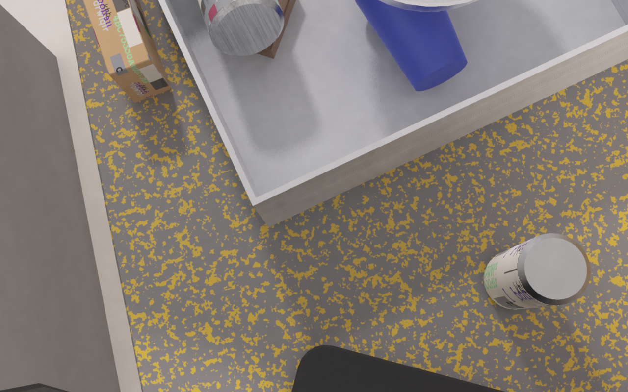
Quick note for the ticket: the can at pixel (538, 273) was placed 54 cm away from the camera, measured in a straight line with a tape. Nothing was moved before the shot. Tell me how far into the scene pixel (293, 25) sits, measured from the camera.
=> 73.3 cm
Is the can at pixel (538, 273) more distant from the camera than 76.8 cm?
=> no
